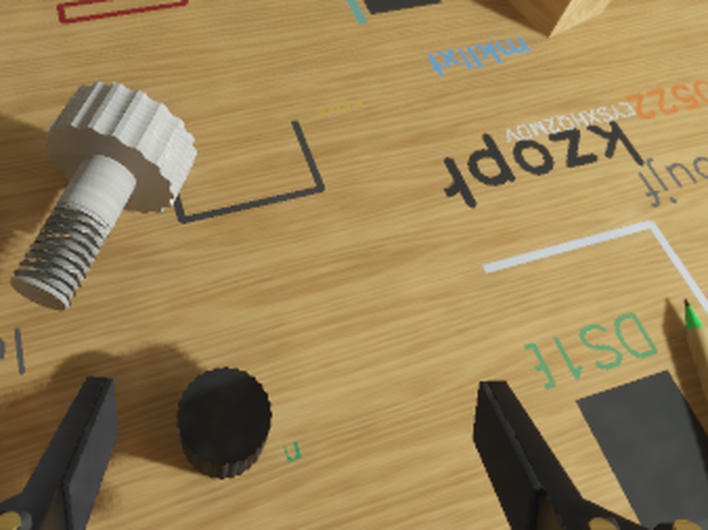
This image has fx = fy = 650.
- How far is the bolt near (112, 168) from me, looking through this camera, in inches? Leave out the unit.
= 8
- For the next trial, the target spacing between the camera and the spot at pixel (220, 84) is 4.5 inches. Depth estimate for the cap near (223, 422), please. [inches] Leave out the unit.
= 7.2
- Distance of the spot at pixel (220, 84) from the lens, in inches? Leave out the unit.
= 10.5
